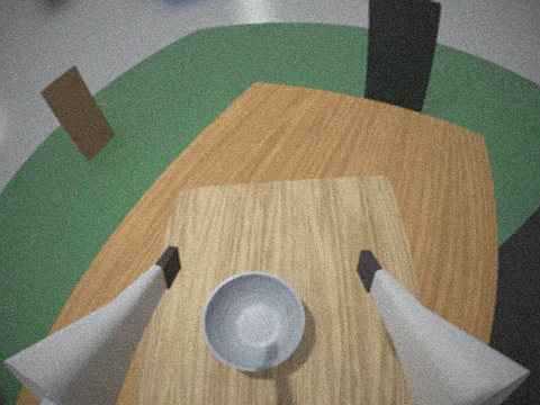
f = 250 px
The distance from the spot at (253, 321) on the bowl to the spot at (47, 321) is 1.737 metres.
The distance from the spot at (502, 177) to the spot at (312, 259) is 1.801 metres.
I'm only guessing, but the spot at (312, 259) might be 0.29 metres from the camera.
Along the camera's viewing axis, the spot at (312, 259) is 0.264 metres out.
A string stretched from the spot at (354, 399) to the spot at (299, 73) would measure 2.529 metres.
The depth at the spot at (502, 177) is 1.154 metres.
